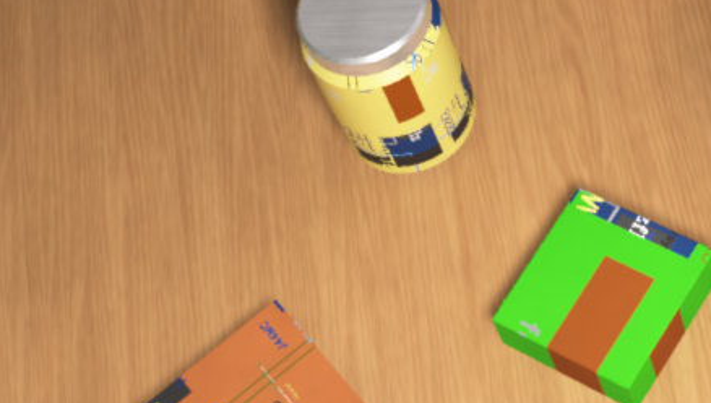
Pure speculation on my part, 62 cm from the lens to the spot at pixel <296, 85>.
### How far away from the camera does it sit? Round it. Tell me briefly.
The camera is 104 cm from the spot at pixel <296, 85>.

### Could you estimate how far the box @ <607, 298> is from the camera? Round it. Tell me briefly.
I'd estimate 90 cm.

